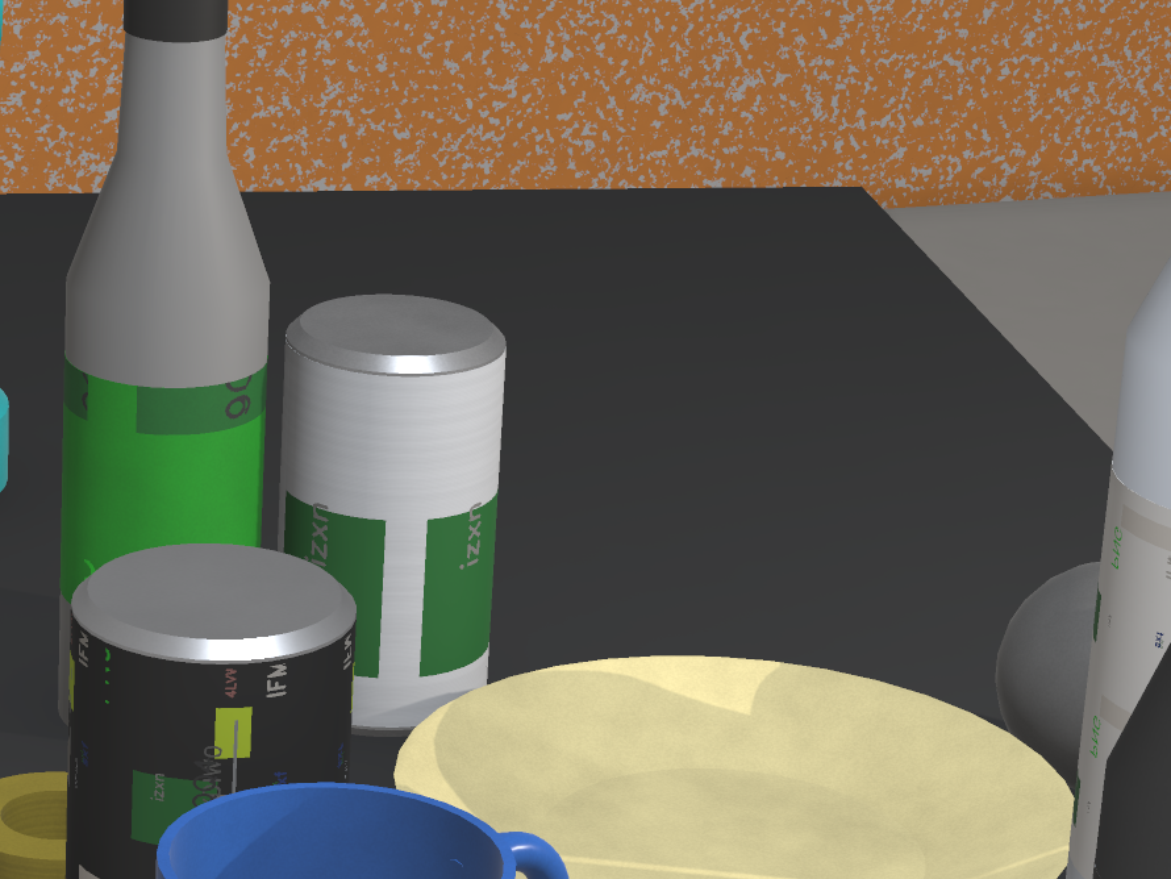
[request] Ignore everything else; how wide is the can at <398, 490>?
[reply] 0.2 feet
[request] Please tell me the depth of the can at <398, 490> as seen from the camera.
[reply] 4.1 feet
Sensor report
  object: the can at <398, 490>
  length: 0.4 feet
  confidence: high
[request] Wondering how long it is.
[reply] 0.4 feet
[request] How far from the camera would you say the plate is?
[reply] 3.7 feet
